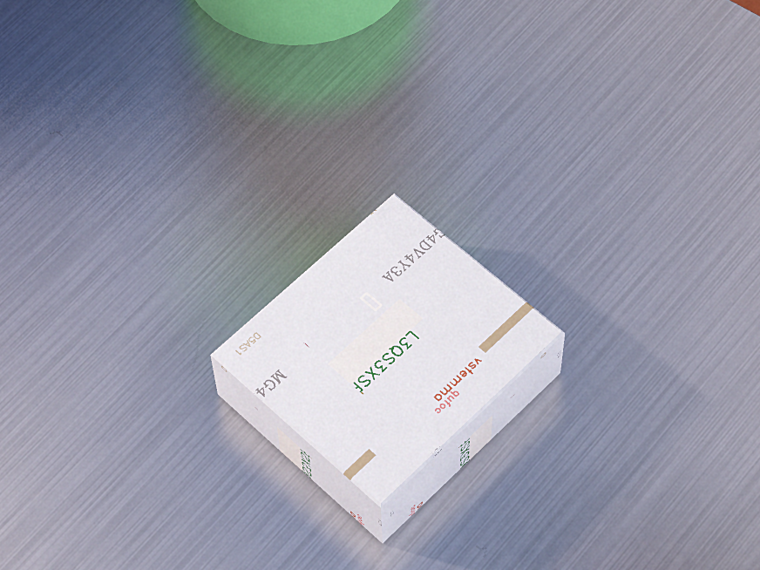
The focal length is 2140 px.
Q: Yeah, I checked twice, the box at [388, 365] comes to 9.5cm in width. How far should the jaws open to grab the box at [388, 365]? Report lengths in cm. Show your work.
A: True span ≈ 9.5 cm, as given
There's nothing to calculate: the width is 9.5 cm.
